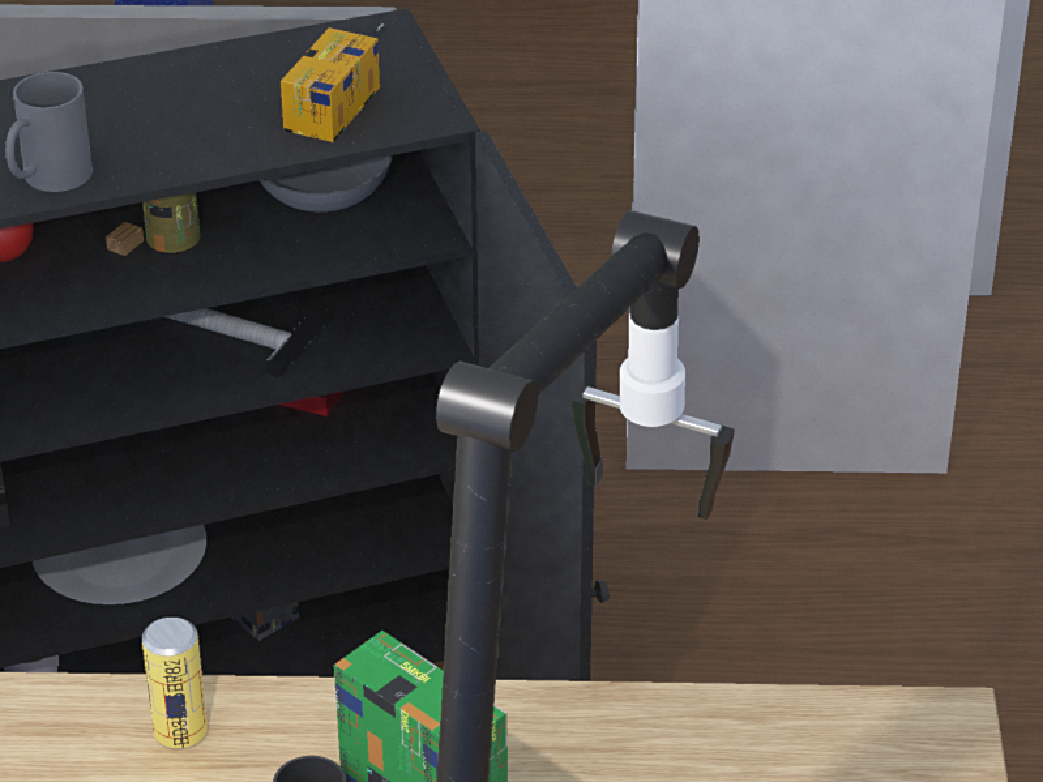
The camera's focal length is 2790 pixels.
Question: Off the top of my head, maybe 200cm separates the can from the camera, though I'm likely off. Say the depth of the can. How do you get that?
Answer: True size ≈ 5.1 cm
Opposite edges: (148, 686), (201, 680)
Size in pixels = sqrt((201 - 148)^2 + (686 - 680)^2) = 53 px
Depth = focal length * true size / size in pixels = 2790 * 5.1 / 53 = 268.5 cm
